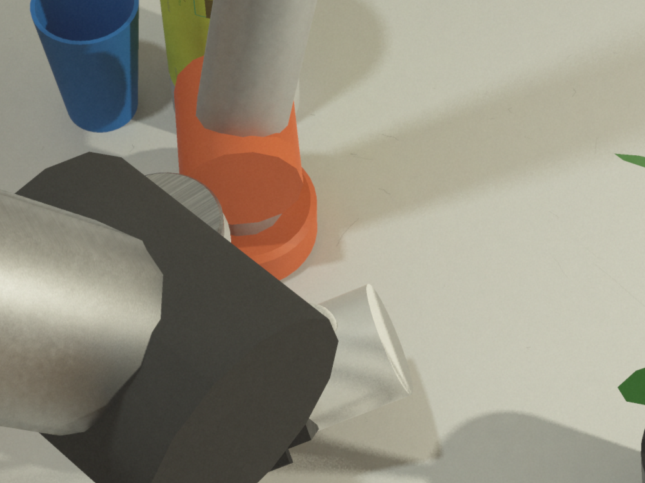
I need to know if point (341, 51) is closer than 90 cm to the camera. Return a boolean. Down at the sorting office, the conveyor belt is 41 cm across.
false
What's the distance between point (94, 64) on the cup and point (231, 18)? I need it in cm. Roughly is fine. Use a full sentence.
Taking depth into account, point (94, 64) on the cup and point (231, 18) are 20 cm apart.
